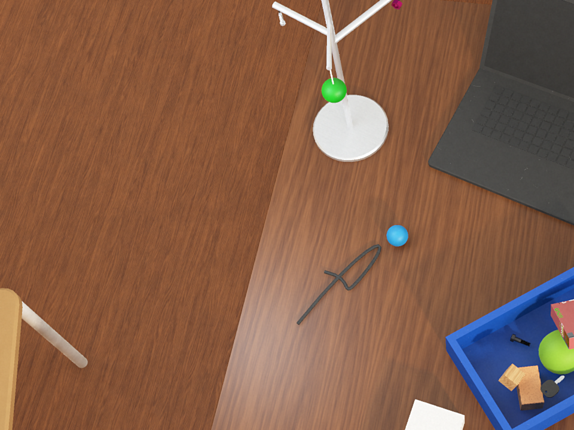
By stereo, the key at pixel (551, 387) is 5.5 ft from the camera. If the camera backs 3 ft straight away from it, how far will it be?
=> 8.5 ft.
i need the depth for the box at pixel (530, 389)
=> About 5.5 ft.
